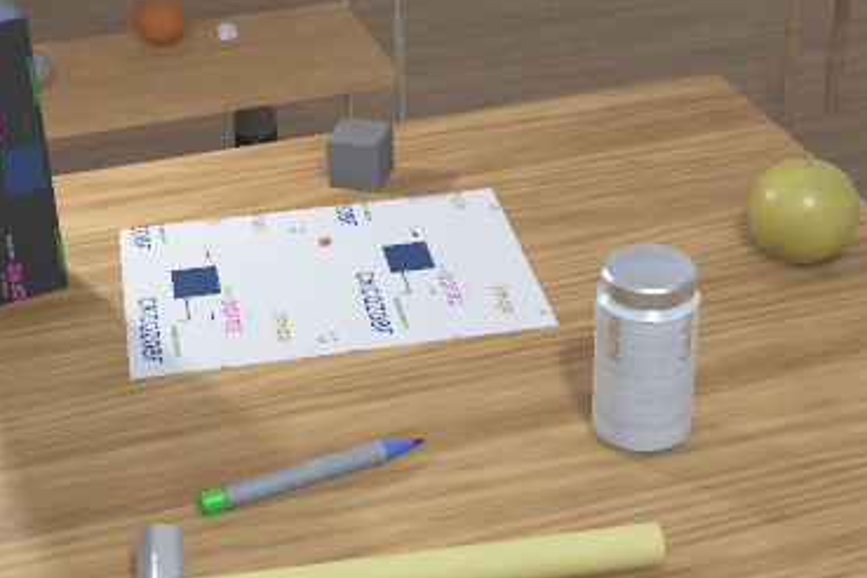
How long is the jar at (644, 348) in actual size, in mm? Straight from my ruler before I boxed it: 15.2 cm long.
152 millimetres

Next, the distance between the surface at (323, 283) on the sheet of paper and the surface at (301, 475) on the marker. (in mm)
About 288 millimetres

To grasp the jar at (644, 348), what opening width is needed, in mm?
About 70 millimetres

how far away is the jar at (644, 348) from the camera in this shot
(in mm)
About 1172 millimetres

